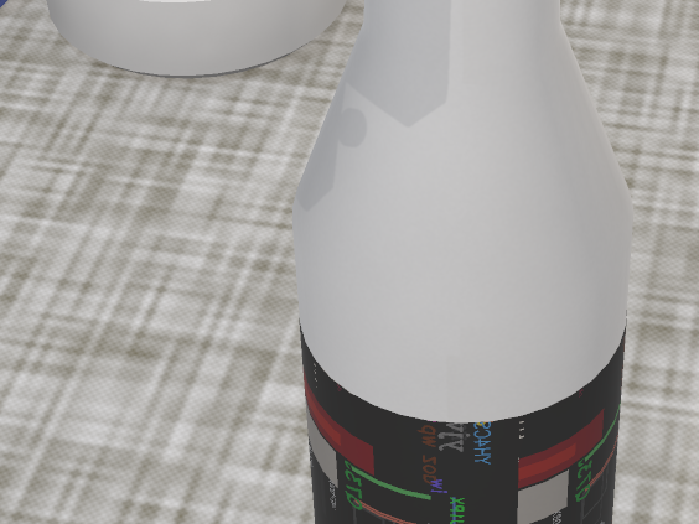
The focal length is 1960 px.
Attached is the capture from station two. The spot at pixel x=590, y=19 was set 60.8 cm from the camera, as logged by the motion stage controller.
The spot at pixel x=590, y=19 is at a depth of 60.8 cm.
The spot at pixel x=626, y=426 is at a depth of 47.8 cm.
